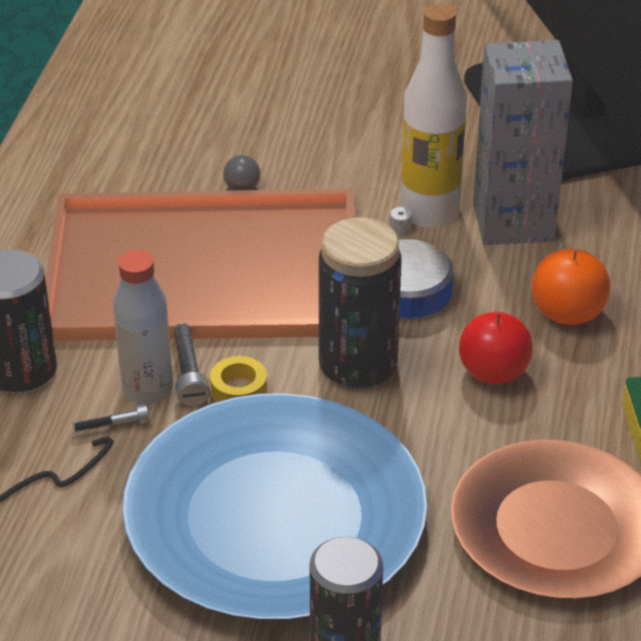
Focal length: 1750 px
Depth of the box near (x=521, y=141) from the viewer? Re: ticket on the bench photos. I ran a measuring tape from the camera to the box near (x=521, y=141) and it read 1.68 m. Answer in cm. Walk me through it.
Distance = 168.0 cm (from the question)
So the depth is 168.0 cm.
